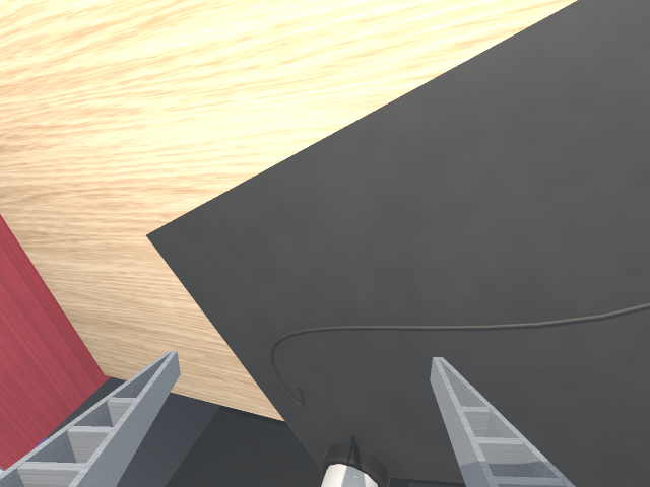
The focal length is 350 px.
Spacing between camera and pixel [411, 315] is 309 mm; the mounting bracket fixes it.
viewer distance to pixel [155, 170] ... 335 mm
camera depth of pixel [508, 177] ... 226 mm
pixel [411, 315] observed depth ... 309 mm
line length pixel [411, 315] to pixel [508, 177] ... 141 mm
